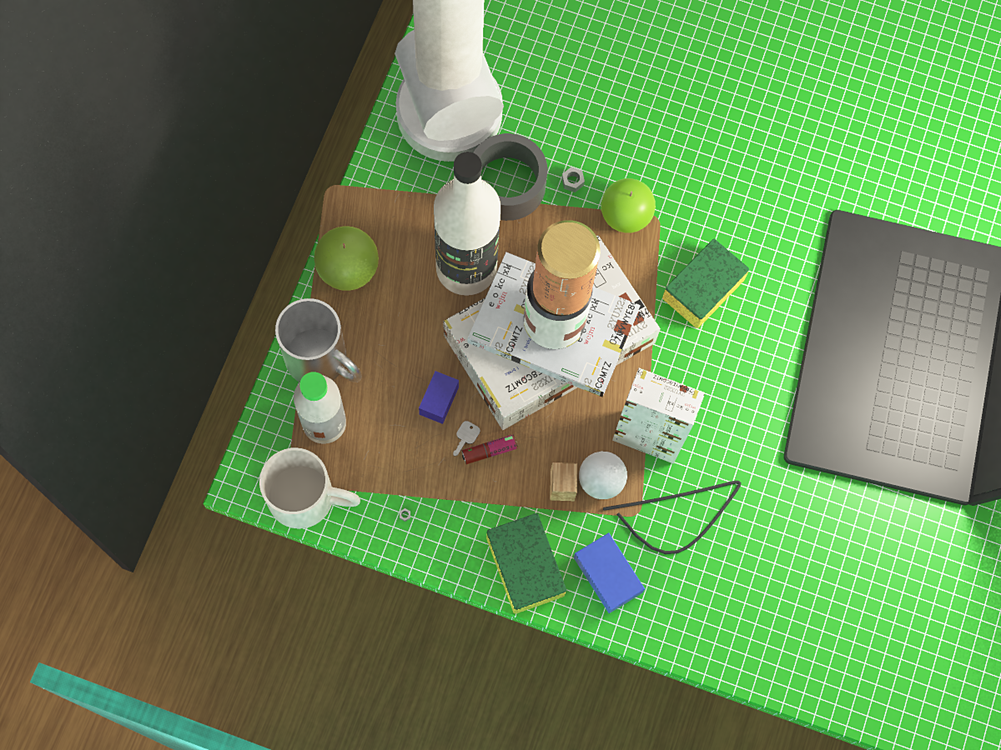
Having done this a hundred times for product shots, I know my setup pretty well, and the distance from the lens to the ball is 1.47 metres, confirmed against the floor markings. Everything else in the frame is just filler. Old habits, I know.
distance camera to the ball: 1.47 metres.
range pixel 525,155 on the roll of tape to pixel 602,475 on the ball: 0.34 metres.
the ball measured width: 0.04 metres.
